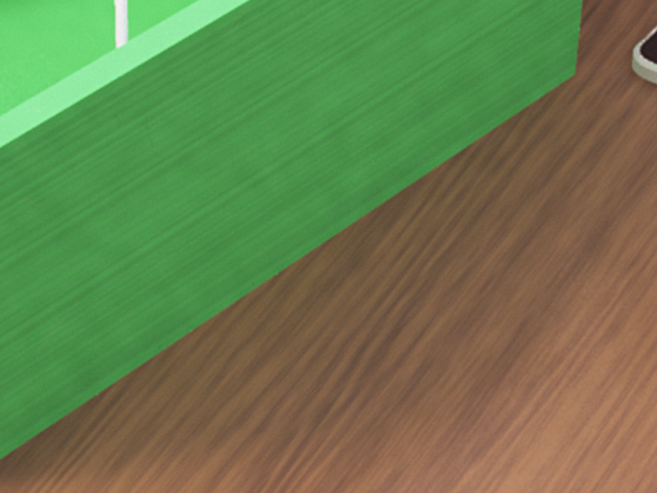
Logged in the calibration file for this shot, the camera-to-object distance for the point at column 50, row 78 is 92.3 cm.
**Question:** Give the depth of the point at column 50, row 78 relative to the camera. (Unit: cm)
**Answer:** 92.3

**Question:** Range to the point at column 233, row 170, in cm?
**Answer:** 81.8

